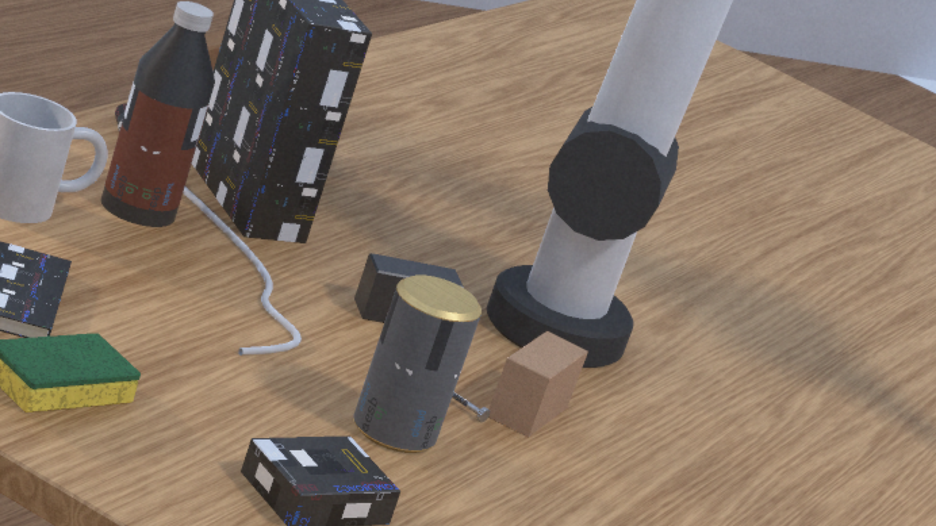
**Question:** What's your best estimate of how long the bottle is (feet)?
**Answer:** About 0.6 feet.

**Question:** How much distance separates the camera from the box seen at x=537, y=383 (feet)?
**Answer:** Roughly 6.8 feet.

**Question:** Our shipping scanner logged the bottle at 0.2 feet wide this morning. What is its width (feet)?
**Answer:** The answer is 0.2 feet.

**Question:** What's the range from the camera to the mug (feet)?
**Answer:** It's 6.8 feet away.

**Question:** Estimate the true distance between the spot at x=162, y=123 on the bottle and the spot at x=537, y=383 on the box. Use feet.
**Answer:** 1.2 feet

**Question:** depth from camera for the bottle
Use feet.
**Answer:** That's 7 feet.

